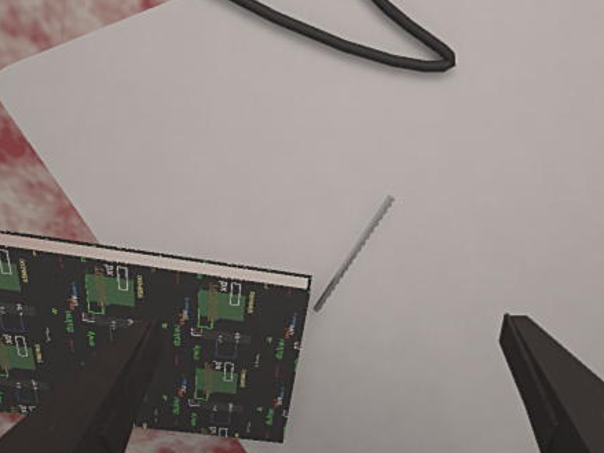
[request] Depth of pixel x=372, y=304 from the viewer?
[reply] Close to 26.7 cm.
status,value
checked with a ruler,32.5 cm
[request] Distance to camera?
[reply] That's 32.5 cm.
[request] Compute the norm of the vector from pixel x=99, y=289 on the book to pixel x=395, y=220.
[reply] Straight line: 18.2 cm.
